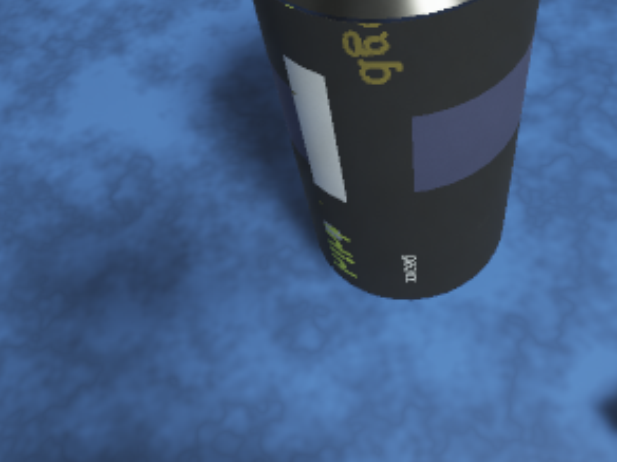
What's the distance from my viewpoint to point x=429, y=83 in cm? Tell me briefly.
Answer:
Approximately 14.4 cm.
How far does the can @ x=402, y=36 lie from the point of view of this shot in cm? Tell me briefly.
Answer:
Roughly 13.3 cm from the viewpoint.
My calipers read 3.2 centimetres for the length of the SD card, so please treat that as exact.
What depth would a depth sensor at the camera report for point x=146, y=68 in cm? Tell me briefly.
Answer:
It's 31.2 cm away.
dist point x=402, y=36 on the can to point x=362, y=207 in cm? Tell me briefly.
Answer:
My estimate is 6 cm.
